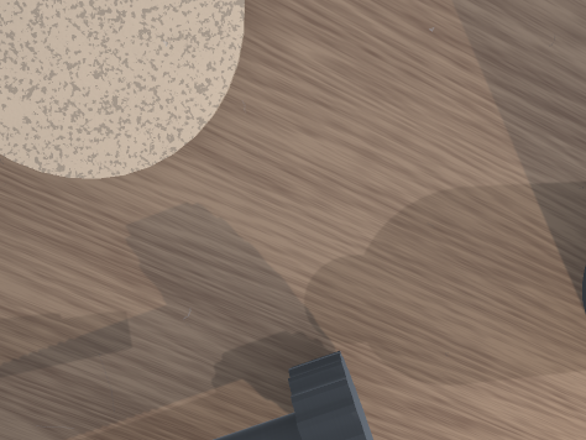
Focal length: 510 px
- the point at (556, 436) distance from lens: 19.7 cm
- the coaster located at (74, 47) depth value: 15.2 cm
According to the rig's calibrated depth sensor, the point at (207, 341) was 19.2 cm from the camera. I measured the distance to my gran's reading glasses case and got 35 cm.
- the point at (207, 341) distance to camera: 19.2 cm
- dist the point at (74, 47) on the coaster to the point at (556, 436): 23.4 cm
